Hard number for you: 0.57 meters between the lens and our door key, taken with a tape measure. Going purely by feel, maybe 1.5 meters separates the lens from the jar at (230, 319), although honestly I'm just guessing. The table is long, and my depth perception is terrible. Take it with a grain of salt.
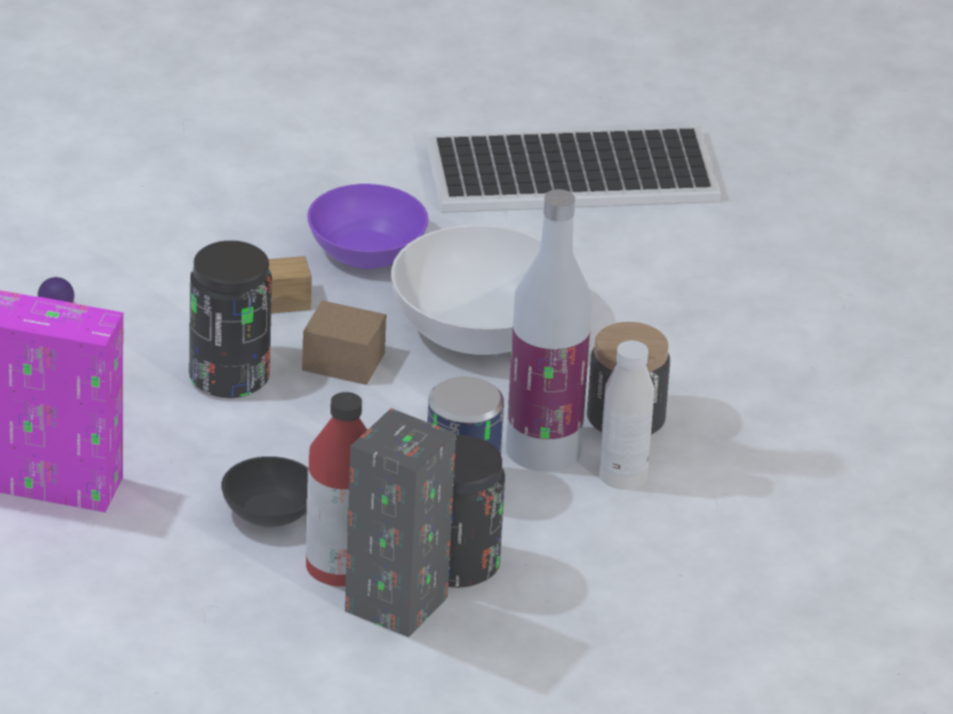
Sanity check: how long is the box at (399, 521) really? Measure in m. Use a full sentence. The true length of the box at (399, 521), not its pixel size, is 0.21 meters.
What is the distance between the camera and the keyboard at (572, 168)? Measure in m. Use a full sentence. The distance between the lens and the keyboard at (572, 168) is 5.31 meters.
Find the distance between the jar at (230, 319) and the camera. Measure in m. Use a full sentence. The jar at (230, 319) has a depth from the camera of 4.93 meters.
